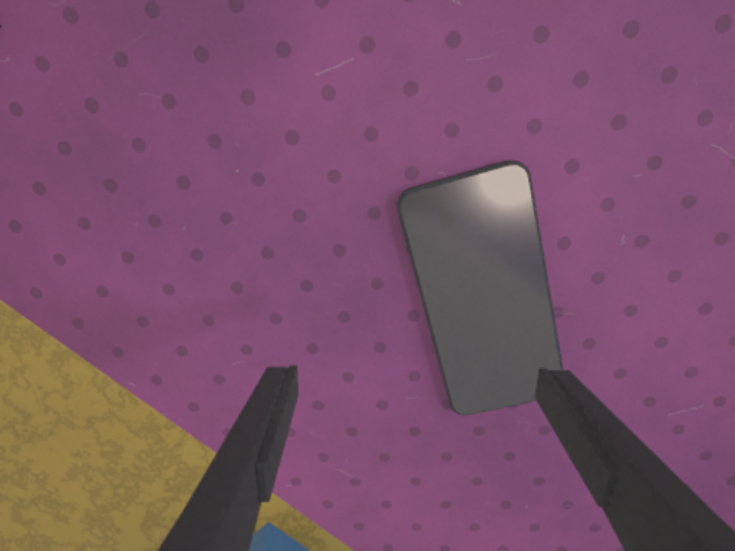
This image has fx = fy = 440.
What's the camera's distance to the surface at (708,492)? Close to 287 millimeters.
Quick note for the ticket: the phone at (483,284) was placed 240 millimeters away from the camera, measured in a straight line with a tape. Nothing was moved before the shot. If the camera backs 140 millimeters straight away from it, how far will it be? That would be 380 millimeters.
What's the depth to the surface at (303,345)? 267 millimeters.
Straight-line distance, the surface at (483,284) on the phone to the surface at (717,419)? 176 millimeters
